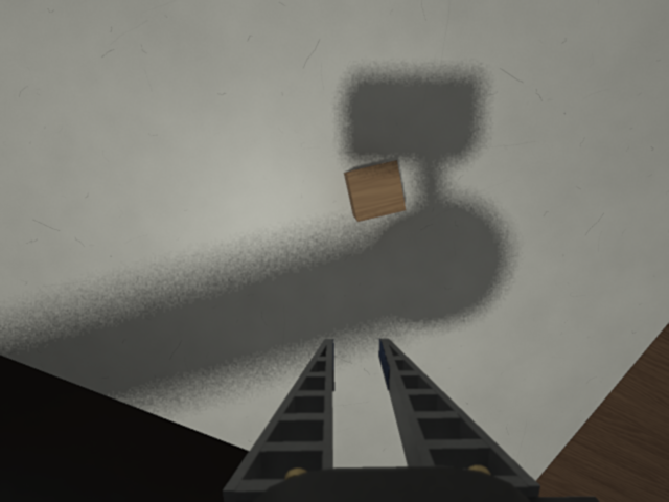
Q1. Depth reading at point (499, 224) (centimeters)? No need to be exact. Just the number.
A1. 19

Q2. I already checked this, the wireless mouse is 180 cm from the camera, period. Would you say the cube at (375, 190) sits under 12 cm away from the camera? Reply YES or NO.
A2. NO.

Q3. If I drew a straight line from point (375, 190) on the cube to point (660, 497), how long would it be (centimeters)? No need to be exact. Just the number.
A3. 174

